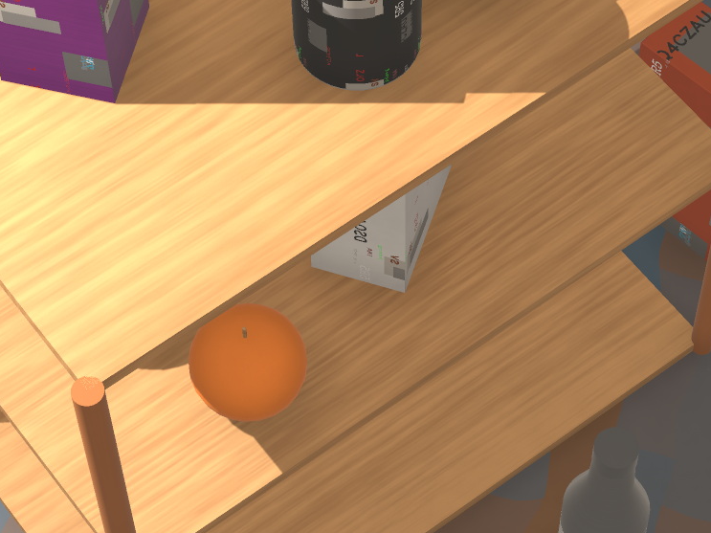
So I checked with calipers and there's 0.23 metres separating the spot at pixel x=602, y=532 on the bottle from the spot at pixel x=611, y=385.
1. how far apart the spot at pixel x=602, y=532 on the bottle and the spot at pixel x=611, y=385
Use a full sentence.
The distance from the spot at pixel x=602, y=532 on the bottle to the spot at pixel x=611, y=385 is 0.23 metres.
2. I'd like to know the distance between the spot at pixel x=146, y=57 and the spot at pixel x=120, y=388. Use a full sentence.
The vector from the spot at pixel x=146, y=57 to the spot at pixel x=120, y=388 has a length of 0.27 metres.
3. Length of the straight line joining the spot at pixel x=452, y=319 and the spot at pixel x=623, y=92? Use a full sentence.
As the crow flies, the spot at pixel x=452, y=319 to the spot at pixel x=623, y=92 is 0.21 metres.
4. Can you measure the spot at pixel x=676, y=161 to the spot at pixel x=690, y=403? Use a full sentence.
As the crow flies, the spot at pixel x=676, y=161 to the spot at pixel x=690, y=403 is 0.27 metres.
